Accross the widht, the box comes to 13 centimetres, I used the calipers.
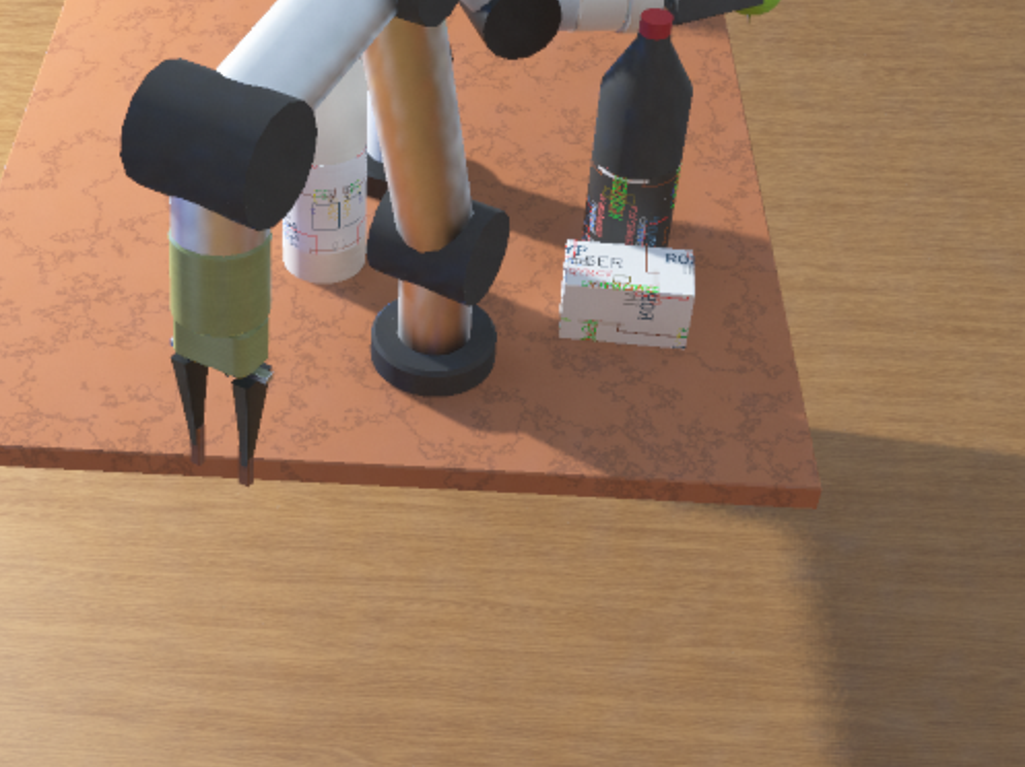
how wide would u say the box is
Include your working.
Actual size = 13.0 cm (given)
There's nothing to calculate: the width is 13.0 cm.
